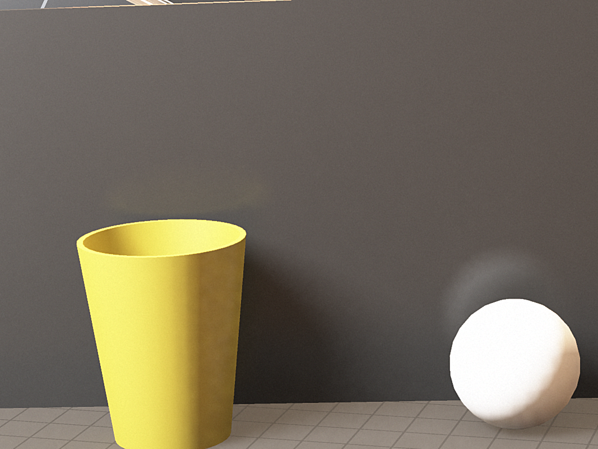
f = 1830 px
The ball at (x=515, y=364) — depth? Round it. 0.91 m
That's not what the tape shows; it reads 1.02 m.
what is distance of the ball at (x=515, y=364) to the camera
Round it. 1.02 m
